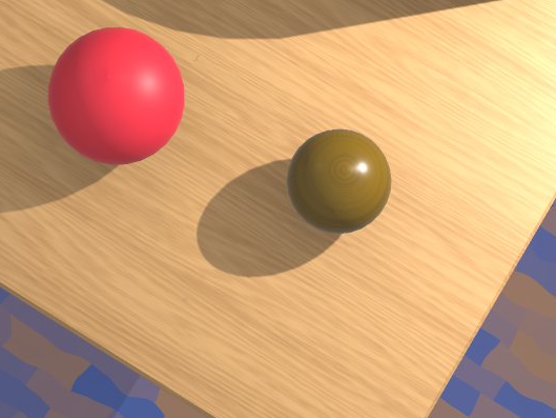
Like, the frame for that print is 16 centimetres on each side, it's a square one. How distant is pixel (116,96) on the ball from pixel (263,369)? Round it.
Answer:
15 centimetres or so.
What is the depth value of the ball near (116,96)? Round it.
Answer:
Estimated at 52 centimetres.
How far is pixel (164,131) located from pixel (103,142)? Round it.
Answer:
Straight line: 3 centimetres.
